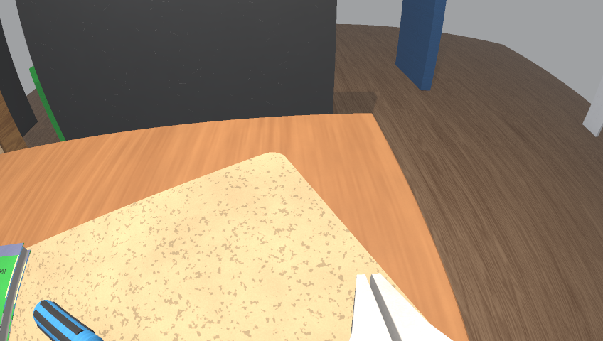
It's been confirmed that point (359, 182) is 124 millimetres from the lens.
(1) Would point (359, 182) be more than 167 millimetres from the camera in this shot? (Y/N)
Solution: N.
